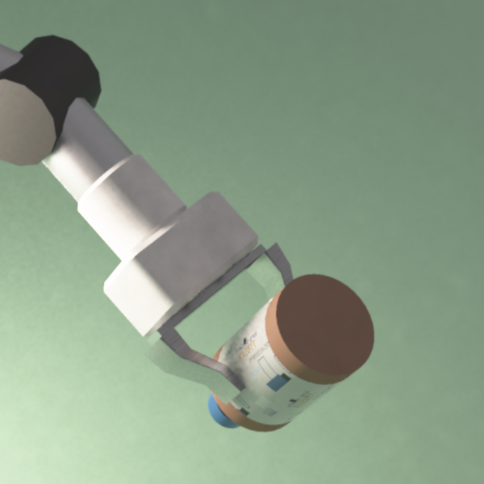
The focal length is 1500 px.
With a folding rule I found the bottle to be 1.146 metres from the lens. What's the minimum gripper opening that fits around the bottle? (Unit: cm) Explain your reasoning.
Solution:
Depth = 114.6 cm, as given
Opposite edges: (250, 319), (322, 396)
Size in pixels = √((322 - 250)² + (396 - 319)²) = 105 px
Real size = depth × size in pixels / focal length = 114.6 × 105 / 1500 = 8.0 cm
